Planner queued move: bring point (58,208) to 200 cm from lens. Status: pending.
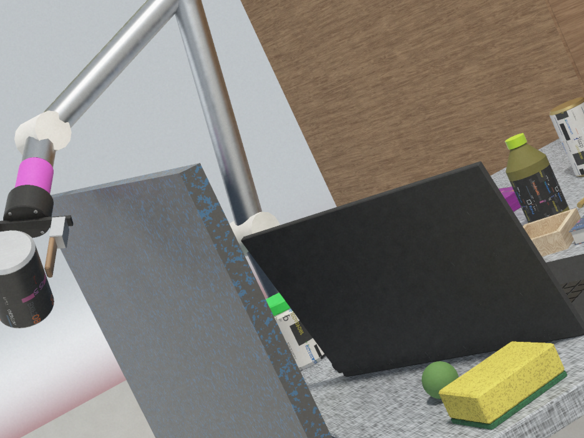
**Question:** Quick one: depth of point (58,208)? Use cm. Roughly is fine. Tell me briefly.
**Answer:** The z-distance from the camera to point (58,208) is 180 cm.

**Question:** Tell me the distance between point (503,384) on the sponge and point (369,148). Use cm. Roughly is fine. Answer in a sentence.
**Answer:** Taking depth into account, point (503,384) on the sponge and point (369,148) are 523 cm apart.

